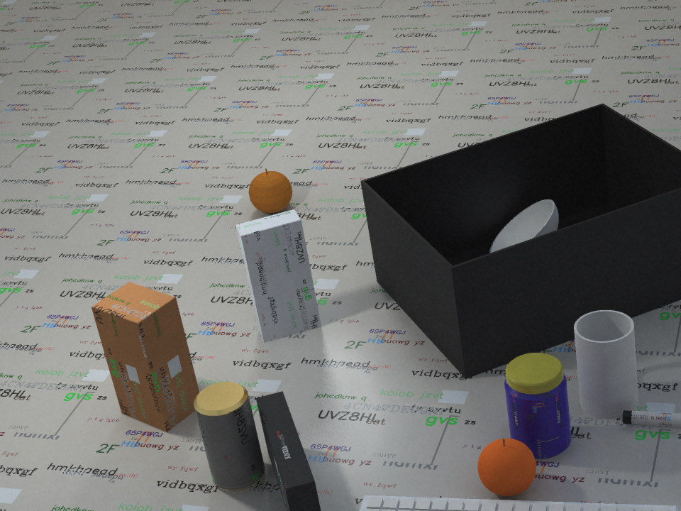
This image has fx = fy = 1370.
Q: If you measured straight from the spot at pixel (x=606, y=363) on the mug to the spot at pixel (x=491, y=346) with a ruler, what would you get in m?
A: 0.2 m
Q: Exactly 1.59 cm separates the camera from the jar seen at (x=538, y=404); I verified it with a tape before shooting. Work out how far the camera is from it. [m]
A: Roughly 1.59 m. The 1.59 cm figure must have the wrong number or unit.
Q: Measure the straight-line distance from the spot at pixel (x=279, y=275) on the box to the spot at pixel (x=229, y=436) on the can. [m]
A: 0.34 m
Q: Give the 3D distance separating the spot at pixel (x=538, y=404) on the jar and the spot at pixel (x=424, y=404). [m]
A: 0.22 m
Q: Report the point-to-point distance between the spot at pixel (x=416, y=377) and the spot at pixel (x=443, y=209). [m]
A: 0.32 m
